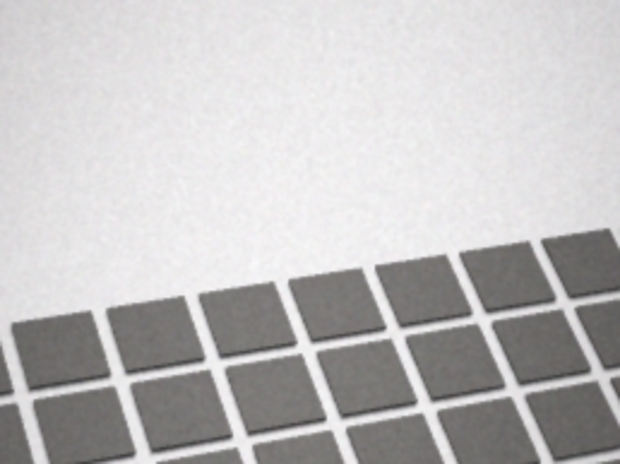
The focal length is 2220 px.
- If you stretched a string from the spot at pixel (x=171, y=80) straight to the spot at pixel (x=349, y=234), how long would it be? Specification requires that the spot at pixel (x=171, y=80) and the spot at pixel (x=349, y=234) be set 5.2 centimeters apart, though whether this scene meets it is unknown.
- 5.6 centimeters
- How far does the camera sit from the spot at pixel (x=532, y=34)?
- 51.5 centimeters
